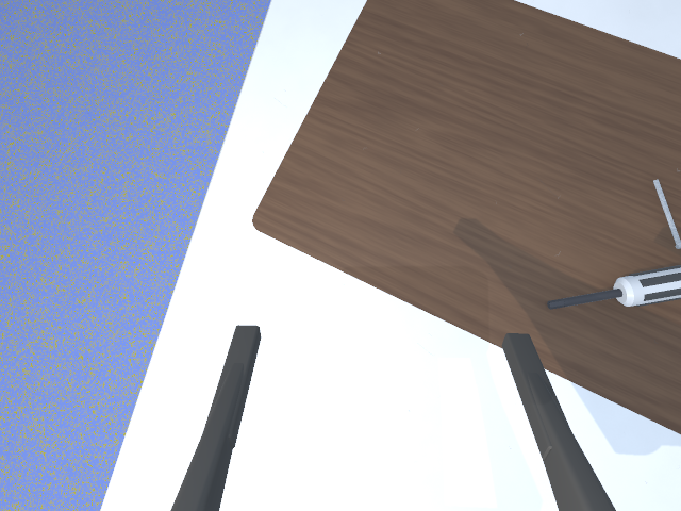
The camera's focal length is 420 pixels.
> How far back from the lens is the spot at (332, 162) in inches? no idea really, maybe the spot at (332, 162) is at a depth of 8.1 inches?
13.8 inches from the camera.
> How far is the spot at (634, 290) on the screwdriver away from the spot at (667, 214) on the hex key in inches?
I get 2.9 inches.
